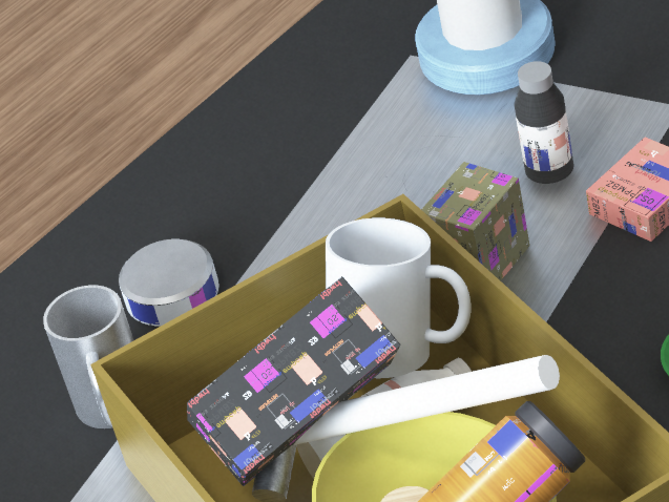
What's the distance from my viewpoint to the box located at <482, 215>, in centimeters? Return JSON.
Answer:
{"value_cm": 196}
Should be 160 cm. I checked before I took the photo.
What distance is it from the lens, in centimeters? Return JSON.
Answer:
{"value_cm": 160}
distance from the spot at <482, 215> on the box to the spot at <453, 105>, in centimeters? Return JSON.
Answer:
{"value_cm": 22}
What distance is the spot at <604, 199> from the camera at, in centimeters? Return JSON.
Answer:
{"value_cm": 165}
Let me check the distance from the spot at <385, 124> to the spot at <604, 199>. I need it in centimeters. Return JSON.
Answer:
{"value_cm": 22}
